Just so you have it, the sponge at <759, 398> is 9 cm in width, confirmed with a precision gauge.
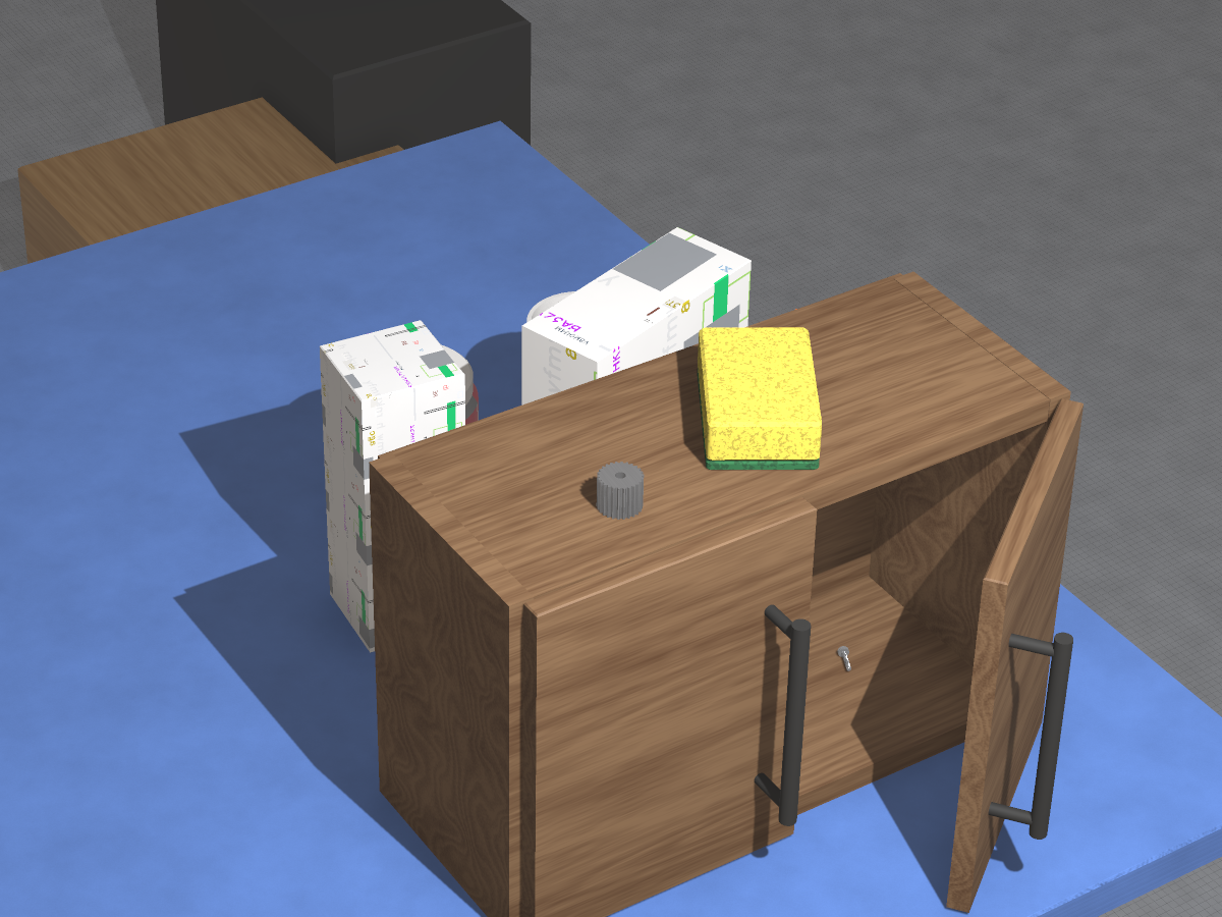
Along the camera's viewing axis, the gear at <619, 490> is 233 cm out.
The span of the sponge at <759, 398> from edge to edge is 9 cm.
